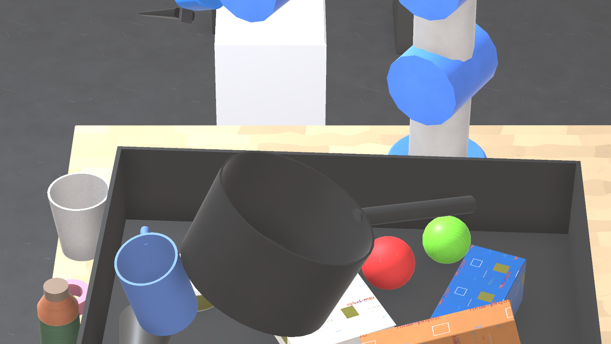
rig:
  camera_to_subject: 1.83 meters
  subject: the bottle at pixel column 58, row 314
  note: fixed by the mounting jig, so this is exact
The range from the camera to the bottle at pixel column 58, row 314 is 1.83 meters.
